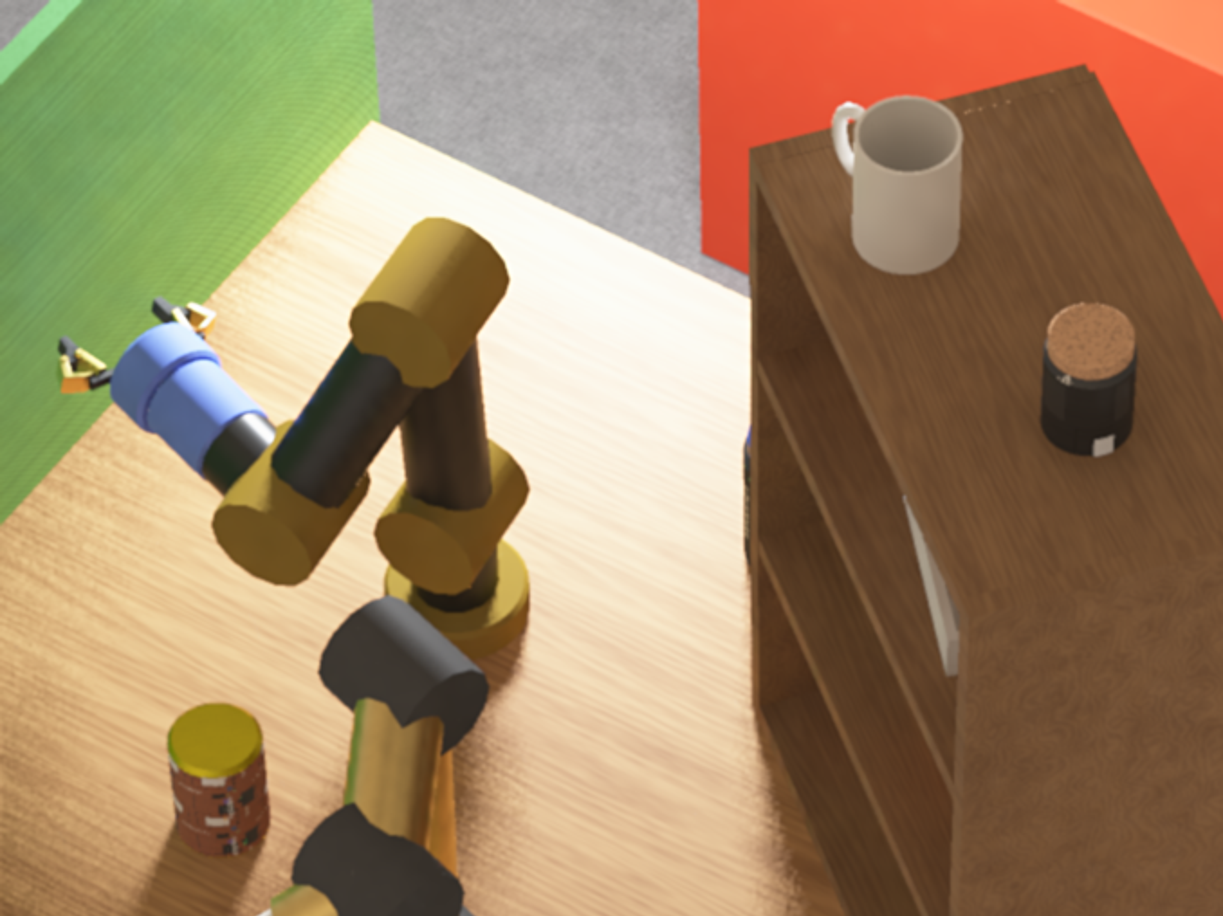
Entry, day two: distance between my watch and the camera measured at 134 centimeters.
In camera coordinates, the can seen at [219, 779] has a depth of 514 centimeters.
